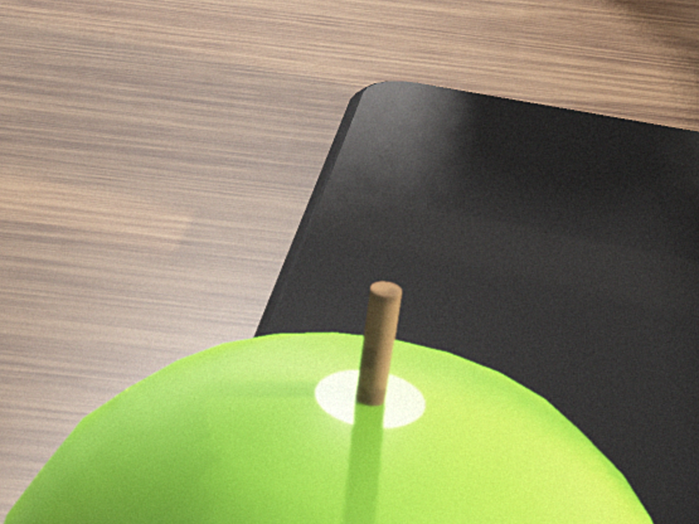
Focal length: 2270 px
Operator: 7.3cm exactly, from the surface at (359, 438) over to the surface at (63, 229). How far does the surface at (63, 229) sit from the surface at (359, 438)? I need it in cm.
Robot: 7.3cm.
